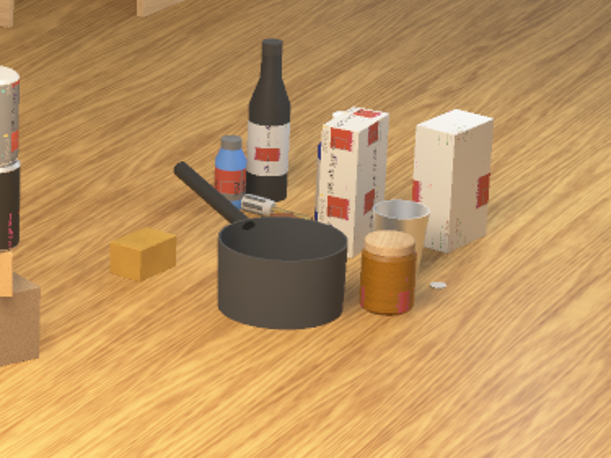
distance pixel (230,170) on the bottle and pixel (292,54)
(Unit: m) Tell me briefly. It comes to 0.79 meters.
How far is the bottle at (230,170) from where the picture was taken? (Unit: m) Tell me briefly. 4.63 meters.
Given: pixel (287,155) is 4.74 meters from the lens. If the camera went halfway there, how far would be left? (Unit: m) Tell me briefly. Going by the figure you gave, it's 2.37 meters.
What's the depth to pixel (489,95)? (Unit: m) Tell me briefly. The depth is 5.28 meters.
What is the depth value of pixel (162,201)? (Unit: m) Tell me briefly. Depth: 4.73 meters.
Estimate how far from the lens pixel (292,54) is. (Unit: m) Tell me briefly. 5.45 meters from the camera.
